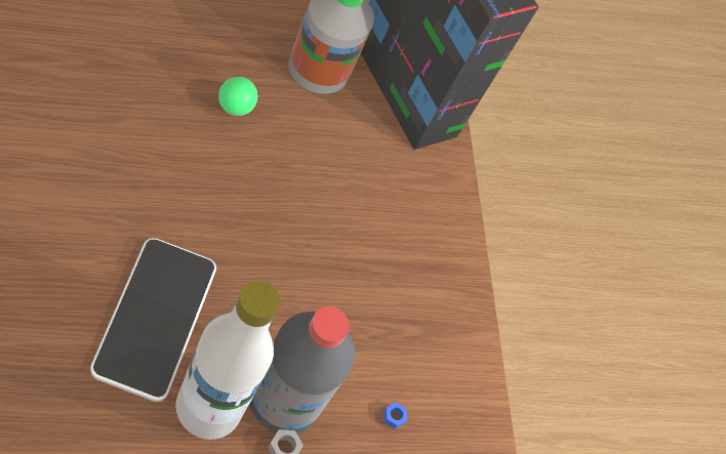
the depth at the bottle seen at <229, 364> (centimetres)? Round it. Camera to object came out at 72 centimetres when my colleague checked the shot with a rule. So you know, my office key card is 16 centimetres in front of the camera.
72 centimetres.
